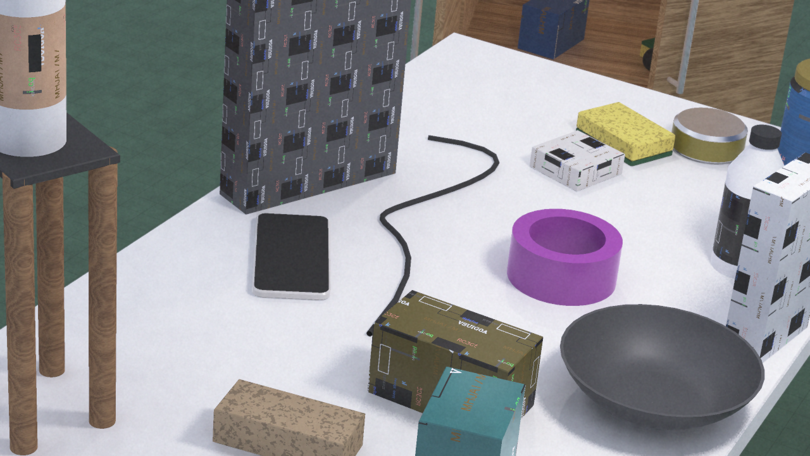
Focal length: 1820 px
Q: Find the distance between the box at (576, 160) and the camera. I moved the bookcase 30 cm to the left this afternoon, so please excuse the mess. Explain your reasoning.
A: True size ≈ 8.5 cm
Opposite edges: (541, 143), (610, 177)
Apparent size = sqrt((610 - 541)^2 + (177 - 143)^2) = 77 px
Depth = focal length * true size / apparent size = 1820 * 8.5 / 77 = 200.9 cm
